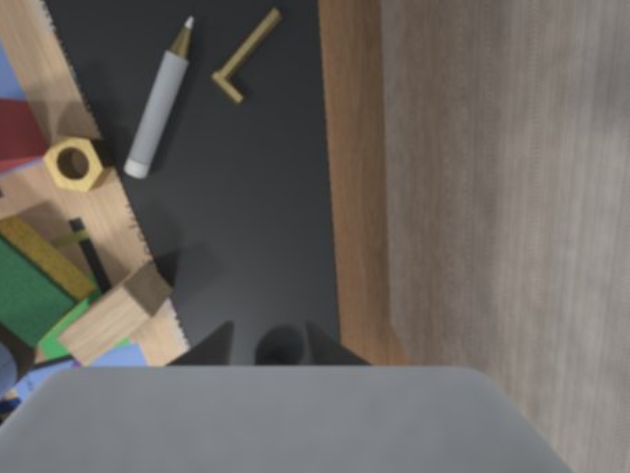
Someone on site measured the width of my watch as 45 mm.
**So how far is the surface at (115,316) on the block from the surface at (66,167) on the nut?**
Roughly 119 mm

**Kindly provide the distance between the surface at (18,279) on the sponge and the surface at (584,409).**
Roughly 559 mm

